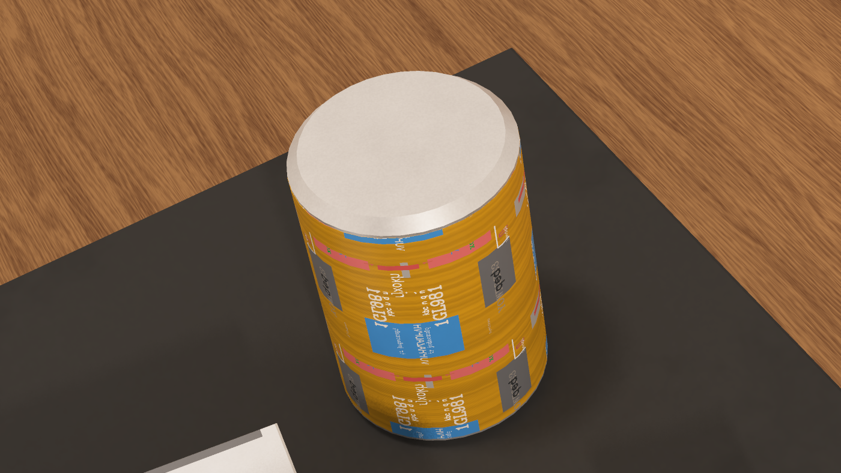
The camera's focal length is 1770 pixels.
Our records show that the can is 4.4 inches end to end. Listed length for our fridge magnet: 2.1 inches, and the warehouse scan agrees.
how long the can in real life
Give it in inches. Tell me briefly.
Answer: From what you told me, 4.4 inches.
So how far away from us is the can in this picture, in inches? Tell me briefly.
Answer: 18.7 inches.
